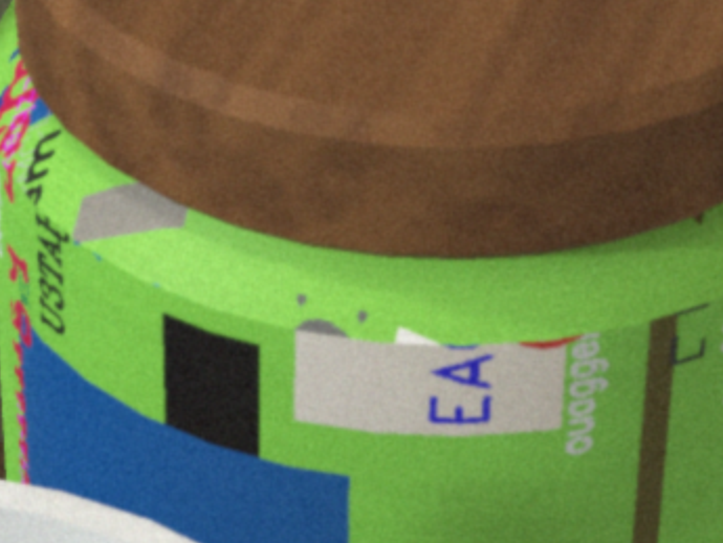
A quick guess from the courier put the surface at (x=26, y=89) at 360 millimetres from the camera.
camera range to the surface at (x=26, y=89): 322 millimetres
